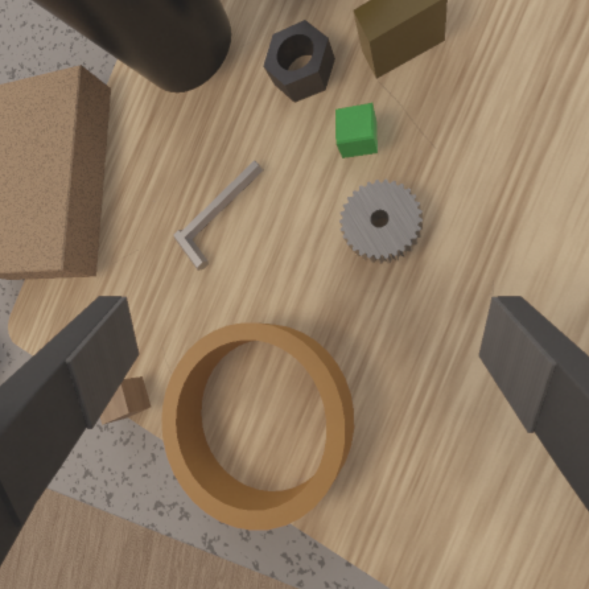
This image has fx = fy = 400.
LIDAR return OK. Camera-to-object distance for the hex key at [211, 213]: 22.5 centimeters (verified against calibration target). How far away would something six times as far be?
135 centimeters.
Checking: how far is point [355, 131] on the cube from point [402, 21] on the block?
5.1 centimeters.
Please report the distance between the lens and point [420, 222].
18.2 centimeters.
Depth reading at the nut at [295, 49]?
21.8 centimeters.
